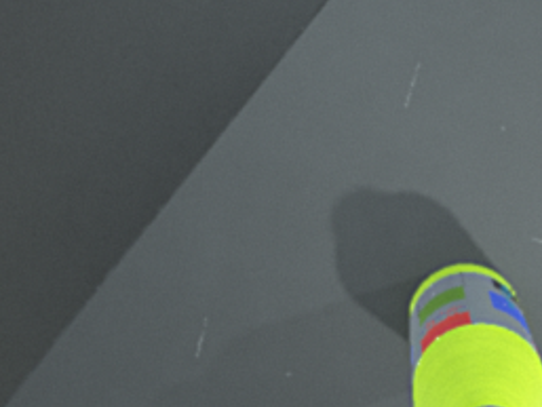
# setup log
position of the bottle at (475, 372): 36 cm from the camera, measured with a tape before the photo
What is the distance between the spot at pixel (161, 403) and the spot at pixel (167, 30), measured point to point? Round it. 66 cm
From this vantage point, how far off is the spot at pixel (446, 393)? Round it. 36 cm
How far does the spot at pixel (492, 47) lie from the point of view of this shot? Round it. 44 cm
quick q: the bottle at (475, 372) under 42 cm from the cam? Yes
